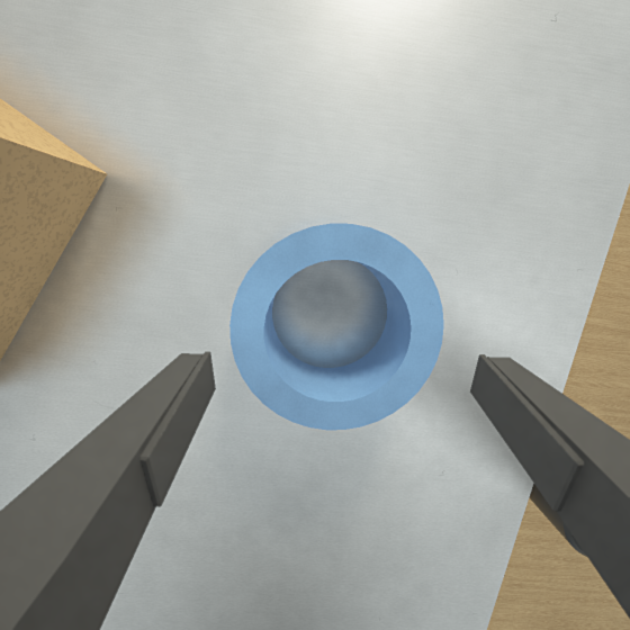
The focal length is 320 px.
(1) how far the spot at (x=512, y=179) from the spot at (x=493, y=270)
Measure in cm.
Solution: 5.6
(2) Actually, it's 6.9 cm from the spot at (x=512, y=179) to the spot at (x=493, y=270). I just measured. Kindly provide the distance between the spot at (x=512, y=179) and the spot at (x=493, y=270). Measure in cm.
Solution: 6.9
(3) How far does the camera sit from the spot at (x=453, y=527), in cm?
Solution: 31.6
